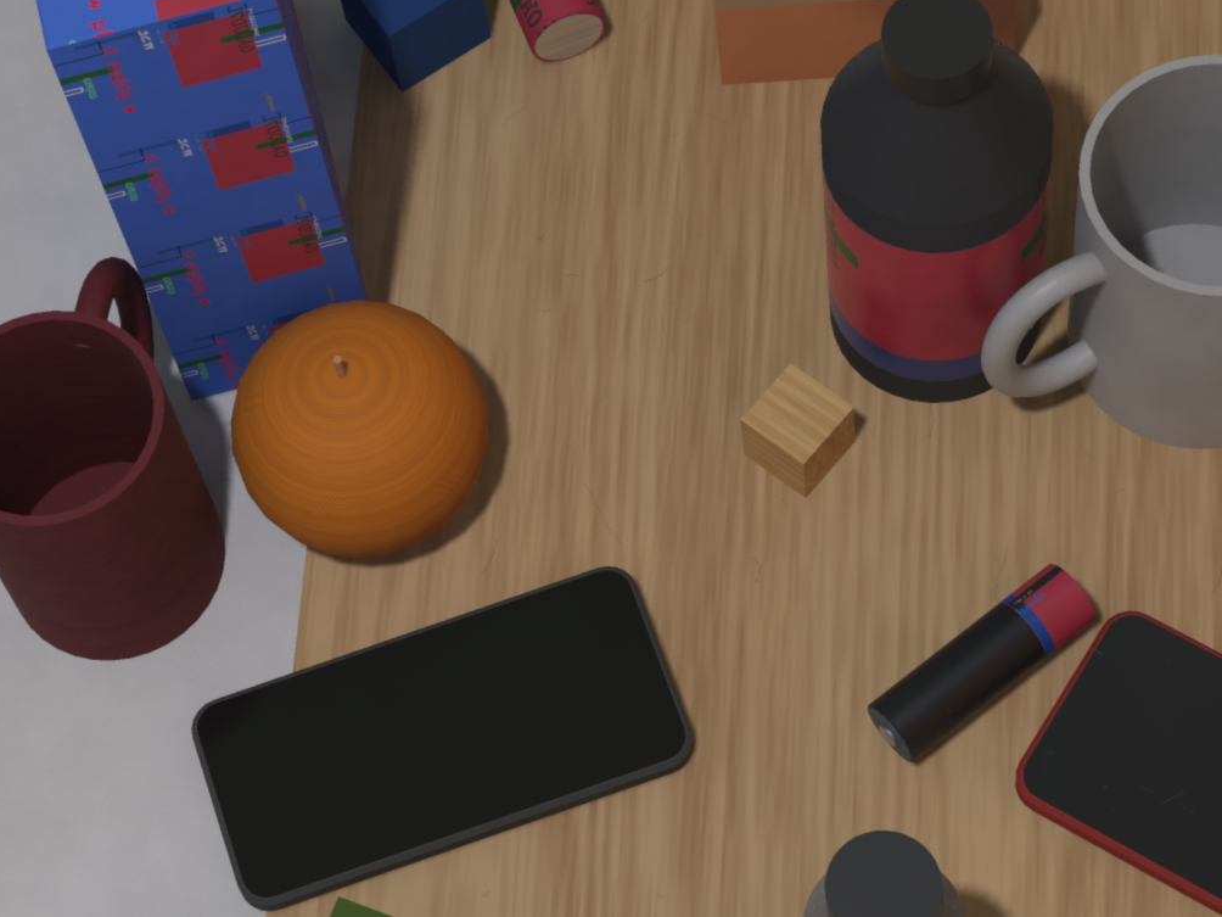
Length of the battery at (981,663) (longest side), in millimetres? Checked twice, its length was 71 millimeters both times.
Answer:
71 mm
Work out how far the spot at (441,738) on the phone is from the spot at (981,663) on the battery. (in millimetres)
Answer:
about 157 mm
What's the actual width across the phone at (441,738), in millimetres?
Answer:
about 67 mm
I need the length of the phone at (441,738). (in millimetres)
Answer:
about 137 mm
